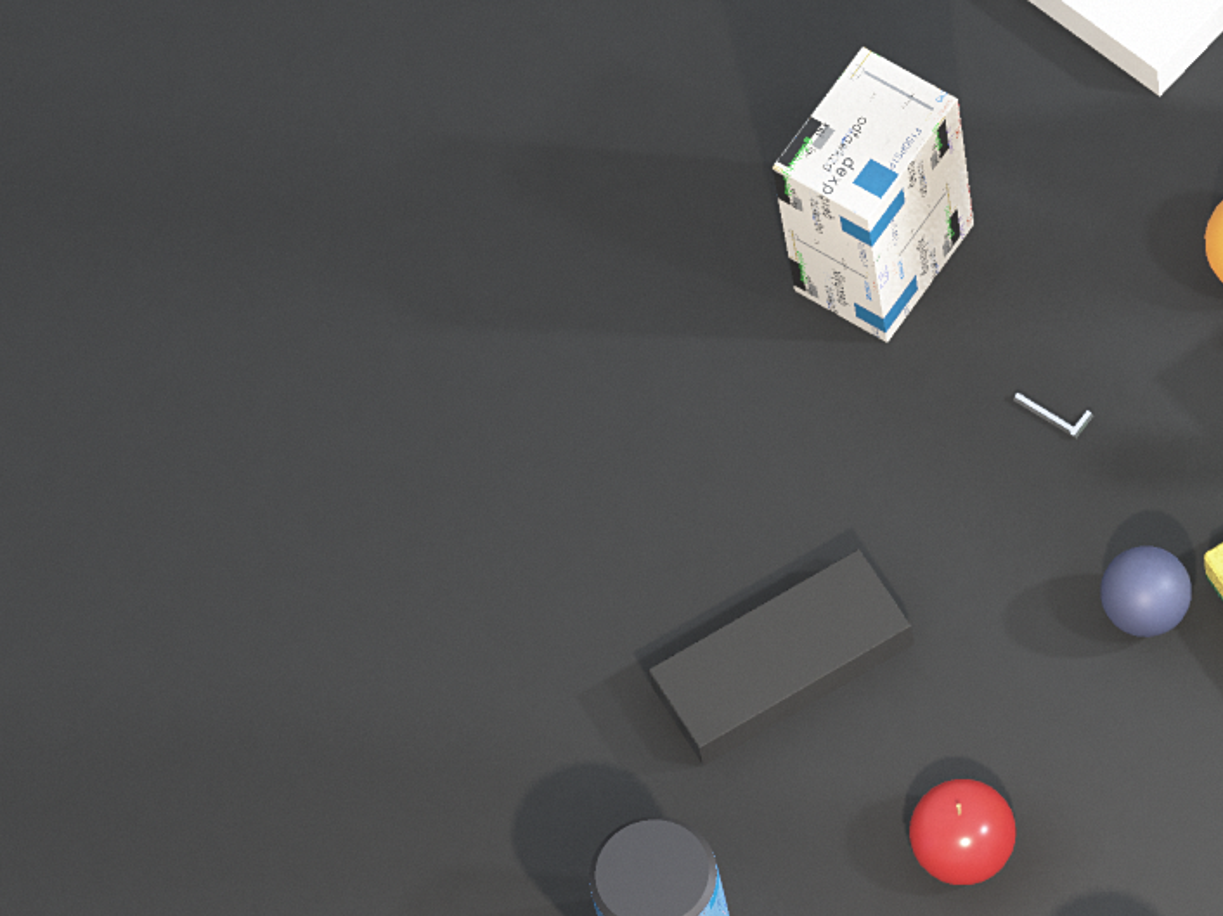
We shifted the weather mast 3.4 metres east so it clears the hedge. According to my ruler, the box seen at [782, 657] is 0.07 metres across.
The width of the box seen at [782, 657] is 0.07 metres.
